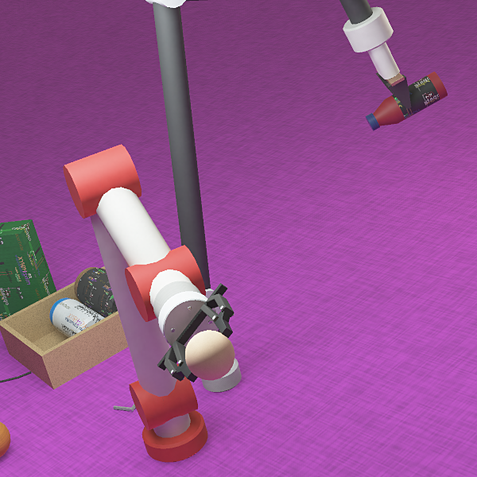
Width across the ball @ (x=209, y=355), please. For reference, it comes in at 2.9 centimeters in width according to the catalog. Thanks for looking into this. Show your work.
Physical size ≈ 2.9 cm (your figure)
So the width is 2.9 cm.
